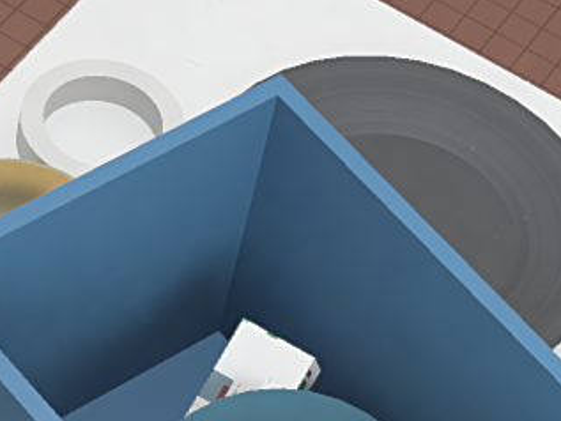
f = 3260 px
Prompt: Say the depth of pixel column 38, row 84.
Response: 205 cm.

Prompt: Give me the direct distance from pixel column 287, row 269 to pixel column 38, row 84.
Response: 26 cm.

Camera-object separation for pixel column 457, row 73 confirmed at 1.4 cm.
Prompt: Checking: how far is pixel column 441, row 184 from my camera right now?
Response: 208 cm.

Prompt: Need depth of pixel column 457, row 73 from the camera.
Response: It looks closer to 213 cm, so I'd double-check that 1.4 cm.

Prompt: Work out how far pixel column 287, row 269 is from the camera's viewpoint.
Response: 188 cm.

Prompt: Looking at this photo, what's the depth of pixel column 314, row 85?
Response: 211 cm.

